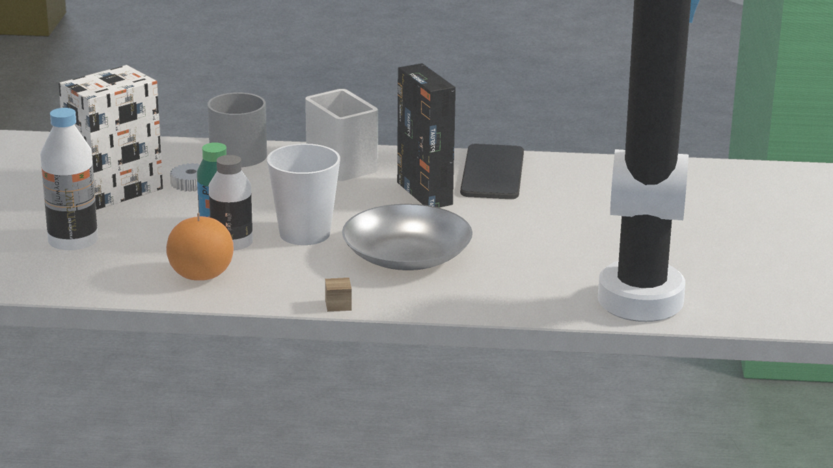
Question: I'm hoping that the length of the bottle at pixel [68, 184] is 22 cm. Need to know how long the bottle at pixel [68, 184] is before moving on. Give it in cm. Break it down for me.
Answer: Distance from the camera ~ 222.1 cm
Edges: (62, 108), (74, 249)
Size in the image = sqrt((74 - 62)**2 + (249 - 108)**2) = 142 px
Focal length ~ 1820 px
True size = distance from the camera * size in the image / focal length = 222.1 * 142 / 1820 = 17.3 cm
